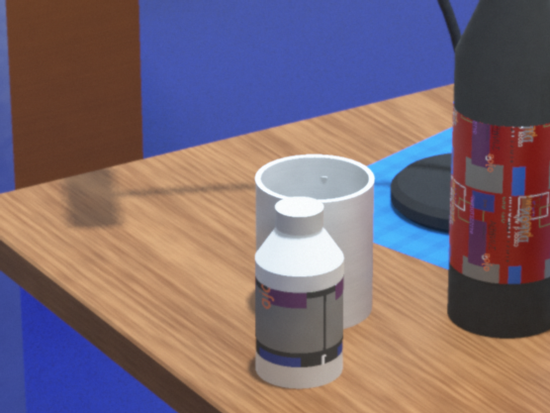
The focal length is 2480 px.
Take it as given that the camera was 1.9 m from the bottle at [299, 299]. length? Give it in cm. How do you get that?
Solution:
Distance from the camera ≈ 190.0 cm (as stated)
Endpoints: (299, 197), (299, 387)
Apparent size = 387 - 197 = 190 px
Actual size = distance from the camera * apparent size / focal length = 190.0 * 190 / 2480 = 14.6 cm
